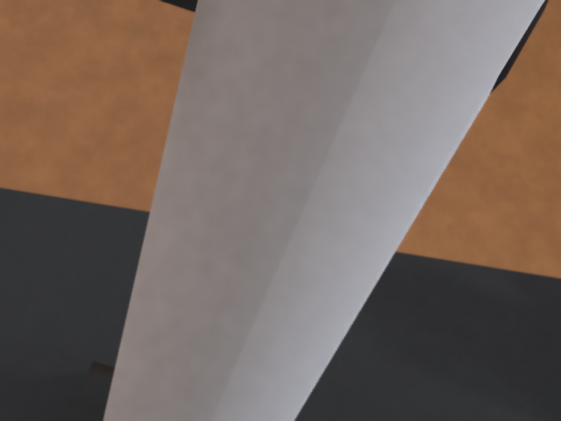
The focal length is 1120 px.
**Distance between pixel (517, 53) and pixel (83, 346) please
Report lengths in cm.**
Roughly 48.3 cm

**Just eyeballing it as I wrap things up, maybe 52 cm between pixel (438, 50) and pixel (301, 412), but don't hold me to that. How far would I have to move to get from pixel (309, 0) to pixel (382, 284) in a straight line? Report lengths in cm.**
Roughly 53.5 cm

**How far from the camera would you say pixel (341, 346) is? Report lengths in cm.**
Roughly 72.7 cm

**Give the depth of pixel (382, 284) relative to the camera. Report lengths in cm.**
Roughly 75.1 cm

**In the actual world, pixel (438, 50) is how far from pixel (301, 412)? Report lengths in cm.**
Roughly 49.7 cm

